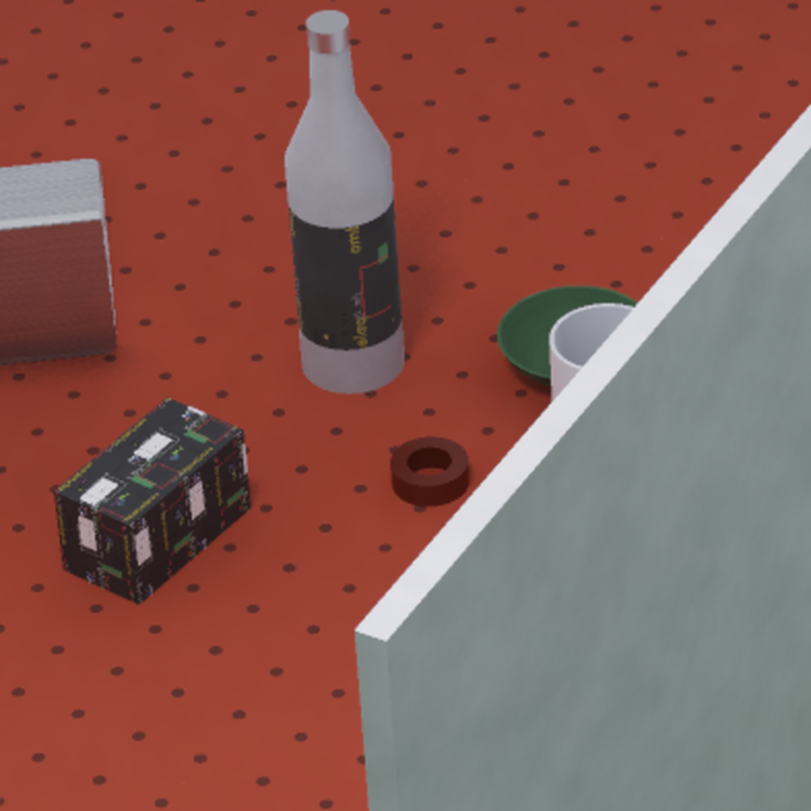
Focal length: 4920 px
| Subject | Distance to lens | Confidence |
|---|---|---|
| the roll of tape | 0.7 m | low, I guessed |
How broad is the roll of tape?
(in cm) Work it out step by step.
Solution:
Distance ≈ 348.1 cm
Edges: (391, 472), (467, 472)
Apparent size = 467 - 391 = 76 px
Real size = distance × apparent size / focal length = 348.1 × 76 / 4920 = 5.4 cm
